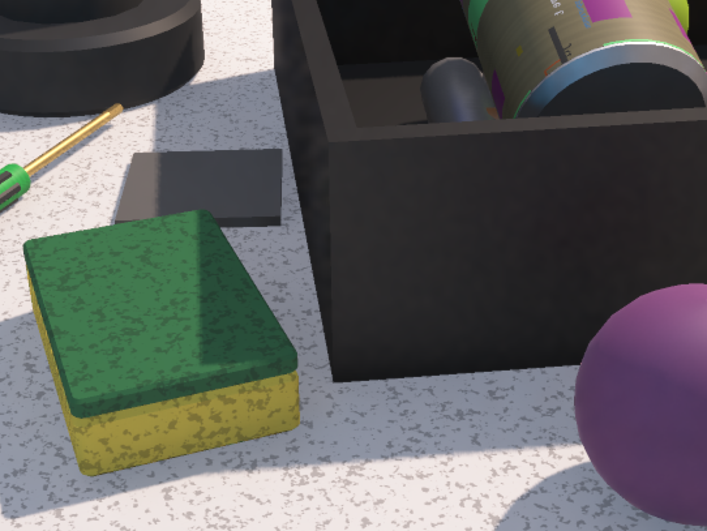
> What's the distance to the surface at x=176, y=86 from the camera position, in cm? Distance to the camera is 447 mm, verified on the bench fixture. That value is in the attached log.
44.7 cm
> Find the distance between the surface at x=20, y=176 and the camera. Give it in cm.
About 36.9 cm
